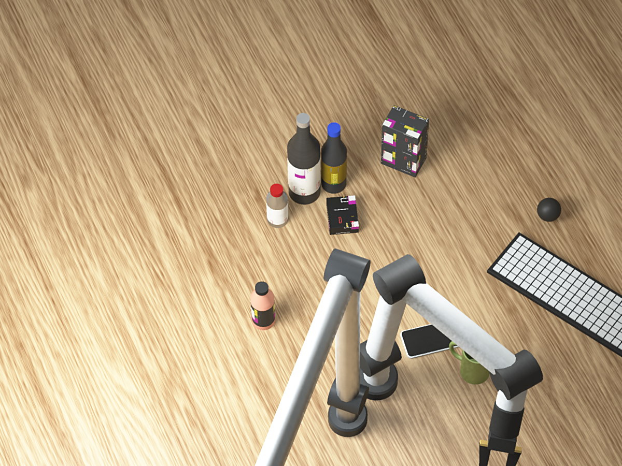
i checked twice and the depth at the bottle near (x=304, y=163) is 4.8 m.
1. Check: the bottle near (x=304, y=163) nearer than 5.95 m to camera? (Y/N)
Y
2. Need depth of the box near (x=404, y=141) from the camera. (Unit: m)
approximately 4.88 m
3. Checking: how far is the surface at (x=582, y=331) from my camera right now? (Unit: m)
approximately 4.75 m
